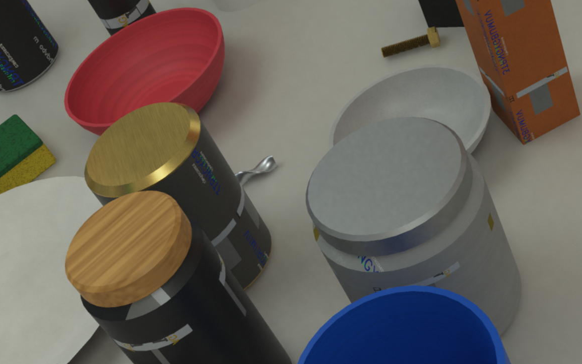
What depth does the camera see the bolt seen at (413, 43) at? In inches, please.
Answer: 26.4 inches
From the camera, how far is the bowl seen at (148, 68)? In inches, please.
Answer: 30.8 inches
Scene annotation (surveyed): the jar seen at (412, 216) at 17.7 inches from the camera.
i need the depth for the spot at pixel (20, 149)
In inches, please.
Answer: 31.4 inches
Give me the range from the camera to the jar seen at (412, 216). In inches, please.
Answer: 17.7 inches
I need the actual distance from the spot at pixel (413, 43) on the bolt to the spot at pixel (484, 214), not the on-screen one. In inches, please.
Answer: 10.8 inches
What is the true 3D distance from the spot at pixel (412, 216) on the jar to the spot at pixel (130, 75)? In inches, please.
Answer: 17.6 inches
